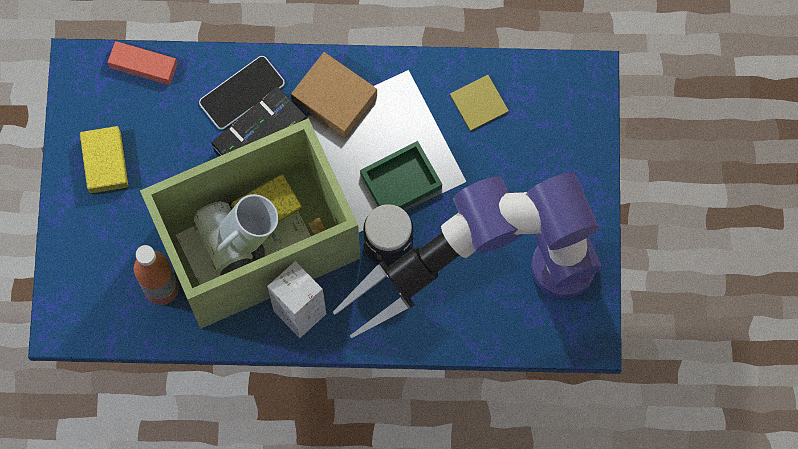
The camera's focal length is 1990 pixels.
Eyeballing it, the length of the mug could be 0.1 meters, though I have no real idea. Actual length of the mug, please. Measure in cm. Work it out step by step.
Depth ≈ 329.6 cm
Opposite edges: (229, 248), (269, 200)
Span in pixels = √((269 − 229)² + (248 − 200)²) = 62 px
True span = depth × span in pixels ÷ focal length = 329.6 × 62 ÷ 1990 = 10.3 cm
